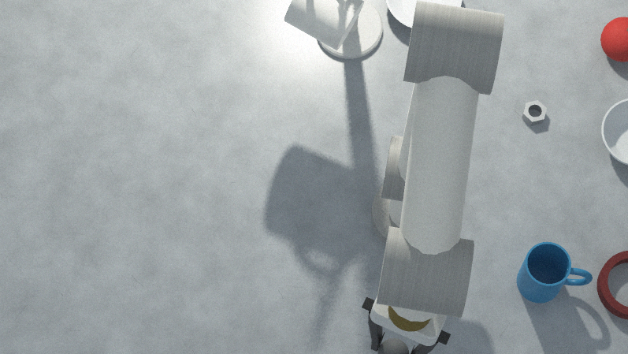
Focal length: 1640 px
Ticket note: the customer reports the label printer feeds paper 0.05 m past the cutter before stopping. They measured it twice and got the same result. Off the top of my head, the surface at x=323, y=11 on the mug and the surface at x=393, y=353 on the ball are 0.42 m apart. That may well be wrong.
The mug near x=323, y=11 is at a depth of 2.26 m.
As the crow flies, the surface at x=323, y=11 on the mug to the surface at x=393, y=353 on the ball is 0.5 m.
